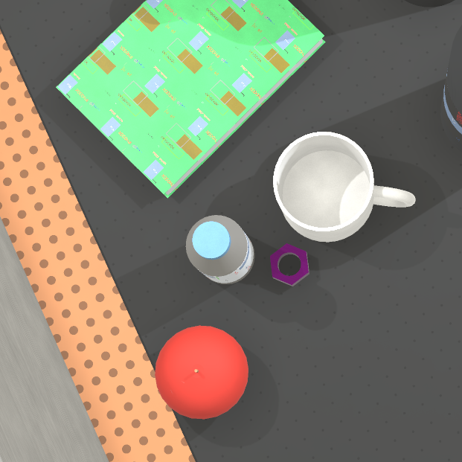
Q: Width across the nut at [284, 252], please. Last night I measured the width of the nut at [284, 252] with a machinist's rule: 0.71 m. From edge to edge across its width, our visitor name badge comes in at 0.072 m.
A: Roughly 0.03 m. The 0.71 m figure must have the wrong number or unit.
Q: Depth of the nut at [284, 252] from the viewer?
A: about 1.49 m
